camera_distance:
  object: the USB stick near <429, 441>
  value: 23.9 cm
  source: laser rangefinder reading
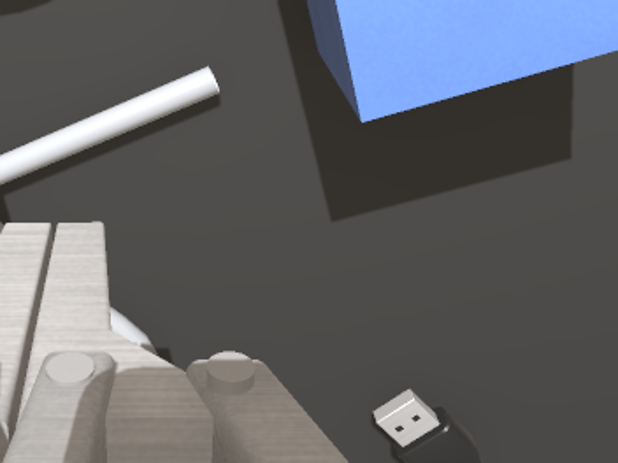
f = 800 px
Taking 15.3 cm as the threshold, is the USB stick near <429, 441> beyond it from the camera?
yes
